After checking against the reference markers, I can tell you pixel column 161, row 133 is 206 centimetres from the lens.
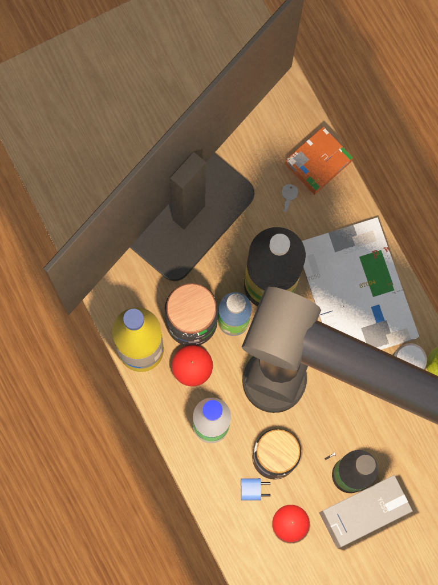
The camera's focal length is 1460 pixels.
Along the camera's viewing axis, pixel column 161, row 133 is 206 centimetres out.
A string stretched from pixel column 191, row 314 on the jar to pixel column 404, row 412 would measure 33 centimetres.
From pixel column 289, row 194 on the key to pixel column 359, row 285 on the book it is 16 centimetres.
